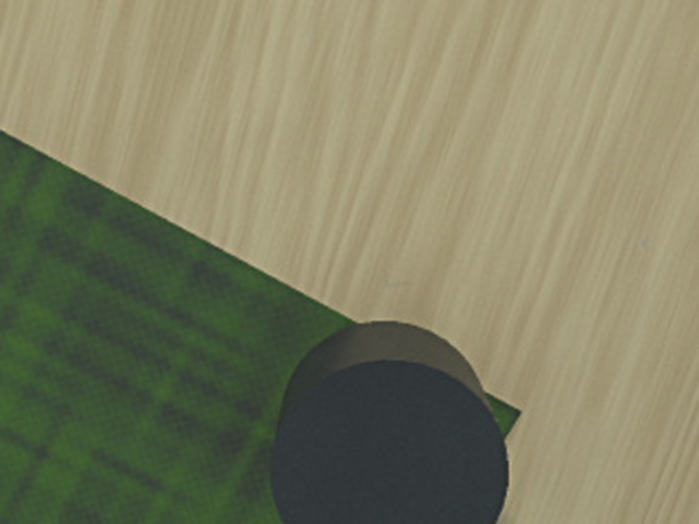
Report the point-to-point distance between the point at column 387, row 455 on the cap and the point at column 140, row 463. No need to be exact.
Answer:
6 cm
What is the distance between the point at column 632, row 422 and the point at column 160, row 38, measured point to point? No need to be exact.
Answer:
13 cm
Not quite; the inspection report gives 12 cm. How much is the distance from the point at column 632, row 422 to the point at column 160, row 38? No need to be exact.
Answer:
12 cm
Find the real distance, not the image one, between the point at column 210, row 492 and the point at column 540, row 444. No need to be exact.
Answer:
7 cm
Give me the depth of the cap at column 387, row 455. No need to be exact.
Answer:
16 cm
